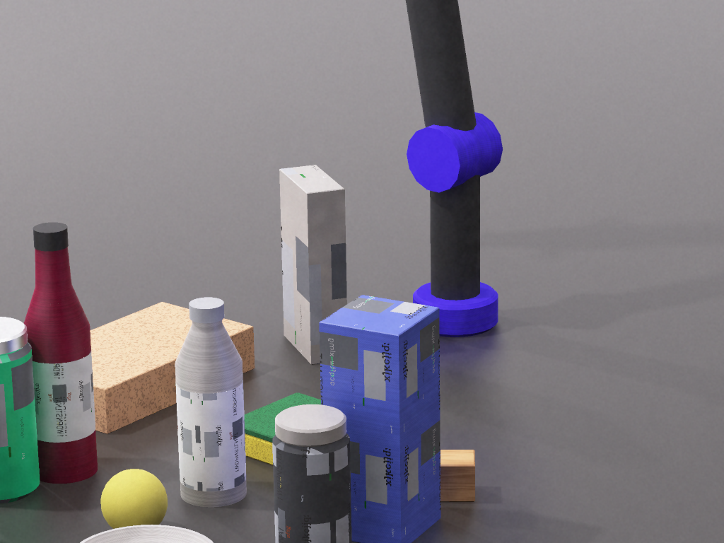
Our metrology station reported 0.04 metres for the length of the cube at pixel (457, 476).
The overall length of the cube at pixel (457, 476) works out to 0.04 metres.
